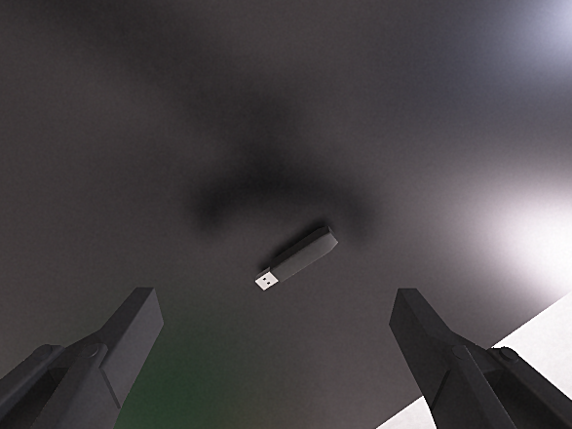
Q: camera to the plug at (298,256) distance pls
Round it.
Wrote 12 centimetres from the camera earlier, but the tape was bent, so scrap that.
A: 14 centimetres
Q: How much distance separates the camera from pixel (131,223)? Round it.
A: 14 centimetres
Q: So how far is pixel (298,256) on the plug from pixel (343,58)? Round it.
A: 10 centimetres
